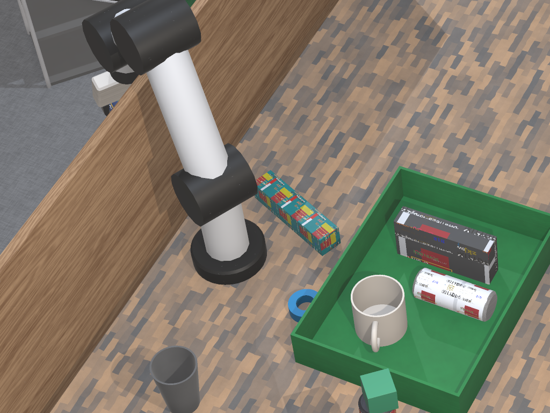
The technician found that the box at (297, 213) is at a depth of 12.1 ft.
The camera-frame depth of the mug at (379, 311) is 11.6 ft.
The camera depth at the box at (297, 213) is 12.1 ft.
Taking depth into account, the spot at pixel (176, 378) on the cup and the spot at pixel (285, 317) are 0.9 ft apart.
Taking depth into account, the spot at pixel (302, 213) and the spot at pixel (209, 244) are 0.7 ft apart.
